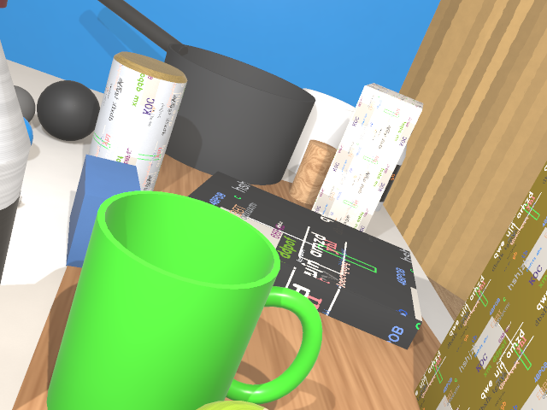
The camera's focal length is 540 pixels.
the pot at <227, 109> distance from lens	24 inches
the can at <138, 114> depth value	18 inches
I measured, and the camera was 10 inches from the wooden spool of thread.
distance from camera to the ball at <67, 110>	21 inches
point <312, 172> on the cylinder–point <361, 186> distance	4 inches
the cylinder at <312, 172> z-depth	26 inches
